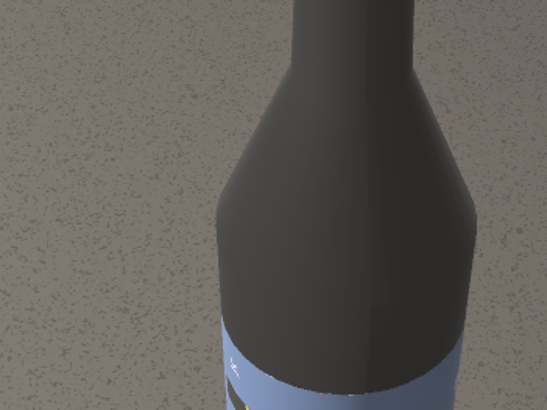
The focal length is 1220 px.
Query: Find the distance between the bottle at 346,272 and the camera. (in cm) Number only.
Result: 32.3
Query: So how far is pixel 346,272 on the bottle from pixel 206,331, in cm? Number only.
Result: 26
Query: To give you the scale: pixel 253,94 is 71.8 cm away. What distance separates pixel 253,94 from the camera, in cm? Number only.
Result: 71.8
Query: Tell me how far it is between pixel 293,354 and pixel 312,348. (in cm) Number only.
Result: 0.7
